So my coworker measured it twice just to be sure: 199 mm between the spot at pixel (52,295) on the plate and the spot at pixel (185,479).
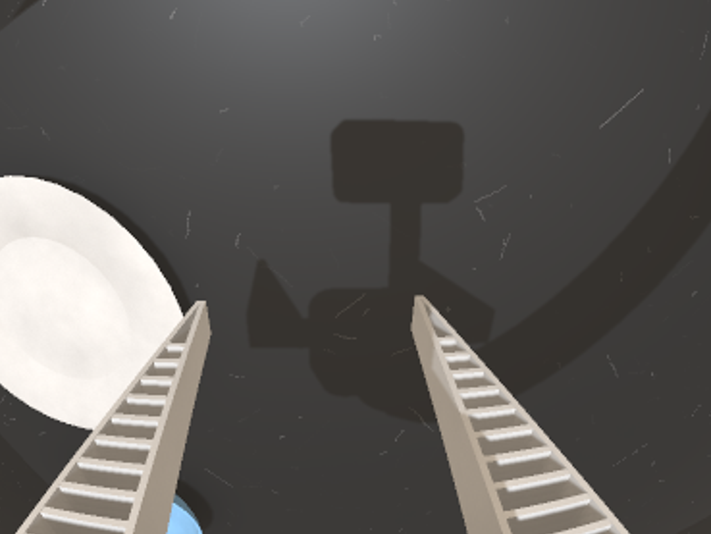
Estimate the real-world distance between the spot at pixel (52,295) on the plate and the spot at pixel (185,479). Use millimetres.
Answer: 199 mm
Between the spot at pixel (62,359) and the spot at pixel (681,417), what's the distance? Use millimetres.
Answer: about 530 mm
